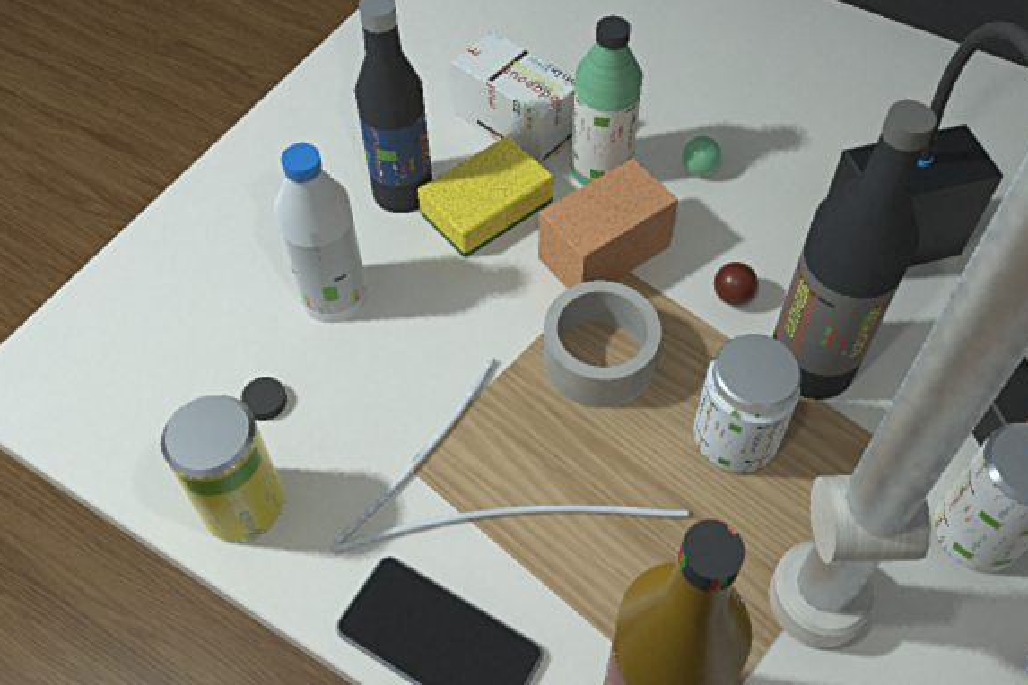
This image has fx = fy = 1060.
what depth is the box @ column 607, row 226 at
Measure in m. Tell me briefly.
Approximately 0.923 m.
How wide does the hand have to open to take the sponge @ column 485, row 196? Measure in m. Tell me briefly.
Close to 0.079 m.
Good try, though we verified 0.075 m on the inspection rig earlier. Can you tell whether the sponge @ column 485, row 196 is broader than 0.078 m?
No.
